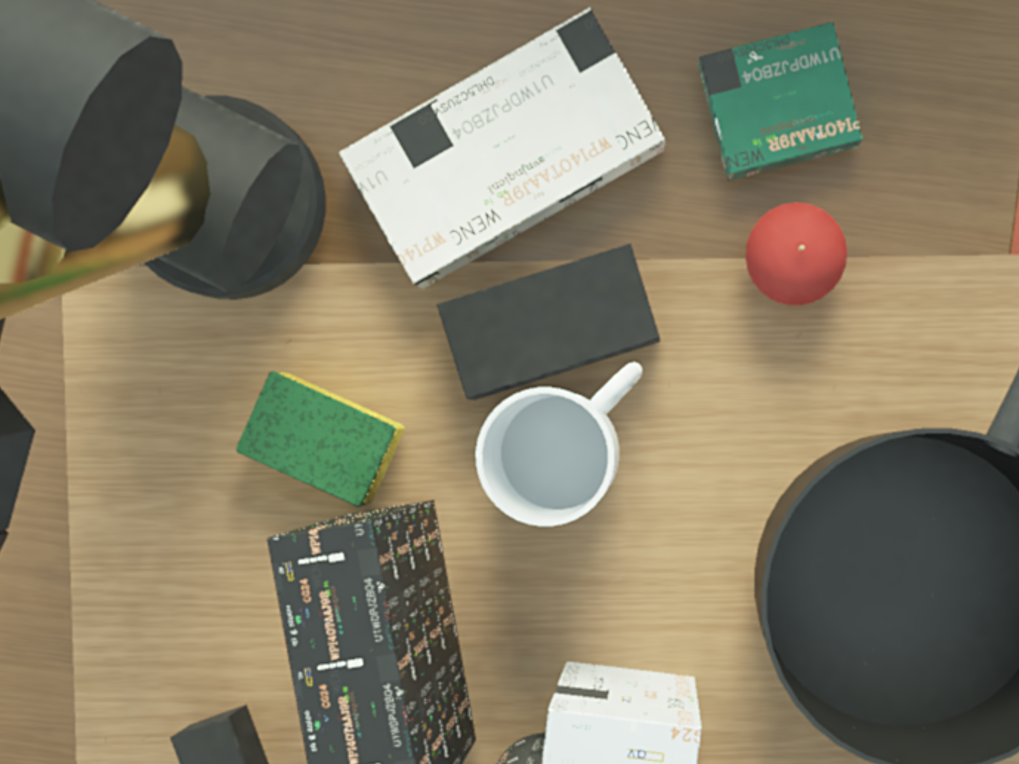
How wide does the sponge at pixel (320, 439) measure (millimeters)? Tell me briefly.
The span of the sponge at pixel (320, 439) from edge to edge is 58 mm.
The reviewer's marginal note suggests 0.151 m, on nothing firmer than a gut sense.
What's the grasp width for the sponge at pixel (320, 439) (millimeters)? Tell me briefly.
The true width of the sponge at pixel (320, 439) is 58 mm.
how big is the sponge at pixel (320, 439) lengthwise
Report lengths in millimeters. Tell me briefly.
The true length of the sponge at pixel (320, 439), not its pixel size, is 90 mm.
